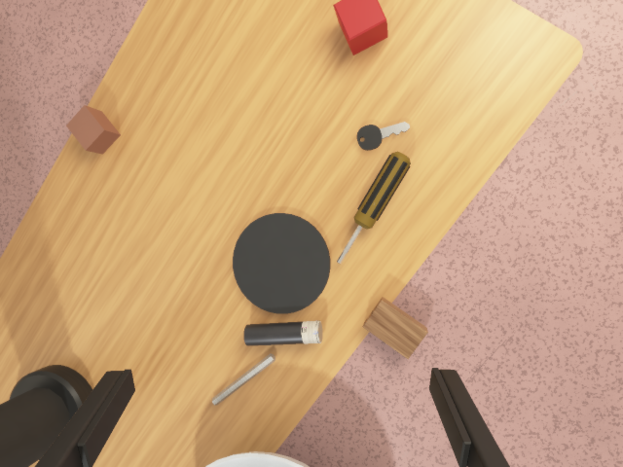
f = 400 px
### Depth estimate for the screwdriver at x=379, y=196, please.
31.3 cm

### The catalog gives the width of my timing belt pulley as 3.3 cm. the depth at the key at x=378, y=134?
32.6 cm

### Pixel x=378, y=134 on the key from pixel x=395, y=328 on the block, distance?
15.5 cm

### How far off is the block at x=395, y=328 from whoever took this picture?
31.6 cm

